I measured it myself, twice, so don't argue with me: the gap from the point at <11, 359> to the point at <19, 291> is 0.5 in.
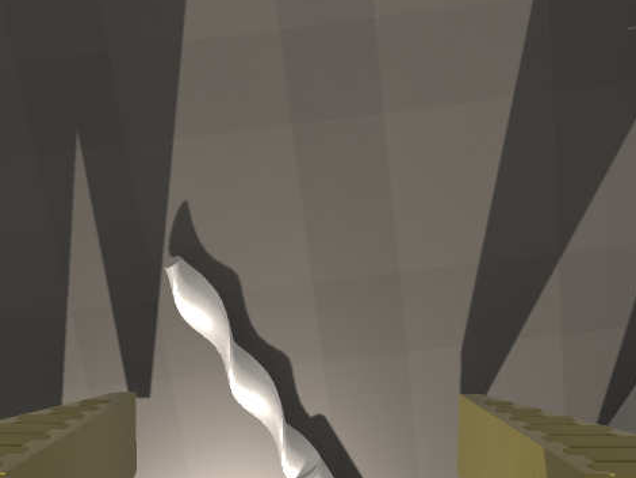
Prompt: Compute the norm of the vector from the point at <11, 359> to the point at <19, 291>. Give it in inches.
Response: A string stretched from the point at <11, 359> to the point at <19, 291> would measure 0.5 in.

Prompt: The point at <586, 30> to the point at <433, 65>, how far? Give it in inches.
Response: The direct distance between the point at <586, 30> and the point at <433, 65> works out to 0.9 in.

